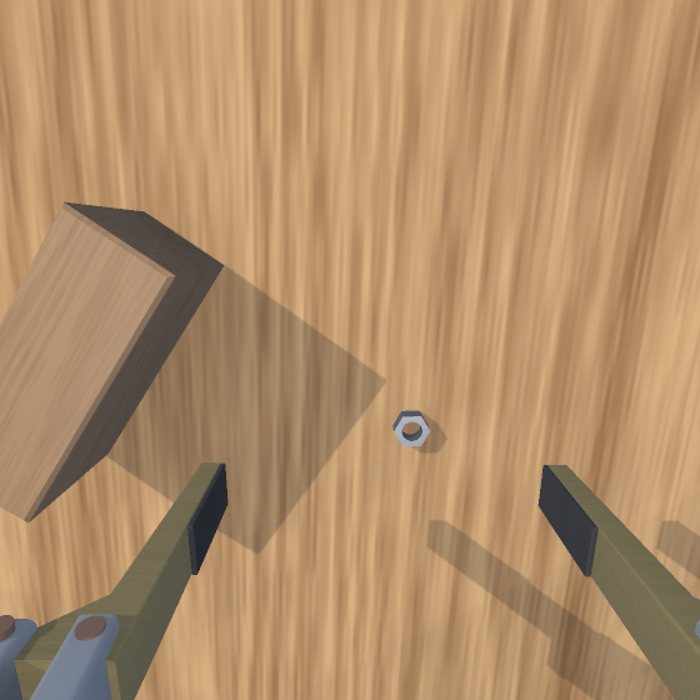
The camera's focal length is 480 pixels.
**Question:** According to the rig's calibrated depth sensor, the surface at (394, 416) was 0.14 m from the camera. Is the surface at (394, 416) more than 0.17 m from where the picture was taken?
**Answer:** no

